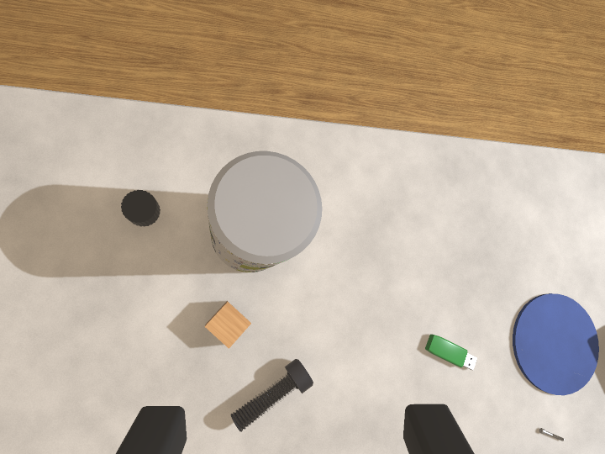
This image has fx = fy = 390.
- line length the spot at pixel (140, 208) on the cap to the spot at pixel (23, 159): 10 cm
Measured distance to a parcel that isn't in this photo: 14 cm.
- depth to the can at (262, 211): 22 cm
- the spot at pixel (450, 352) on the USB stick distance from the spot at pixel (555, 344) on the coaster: 12 cm
